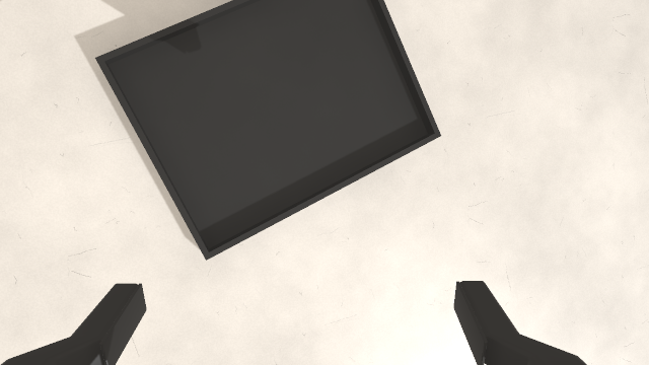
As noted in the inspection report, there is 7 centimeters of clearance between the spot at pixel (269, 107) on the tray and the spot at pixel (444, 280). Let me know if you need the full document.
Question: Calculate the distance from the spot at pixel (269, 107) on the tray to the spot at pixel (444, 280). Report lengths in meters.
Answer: 0.07 metres

